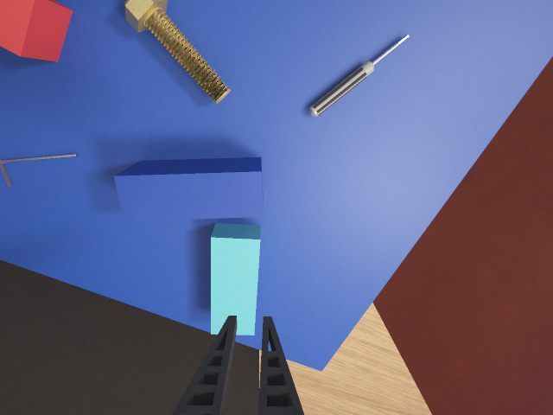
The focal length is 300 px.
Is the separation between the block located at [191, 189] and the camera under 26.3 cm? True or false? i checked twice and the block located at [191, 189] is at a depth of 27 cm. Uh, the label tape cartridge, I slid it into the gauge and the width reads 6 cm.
false
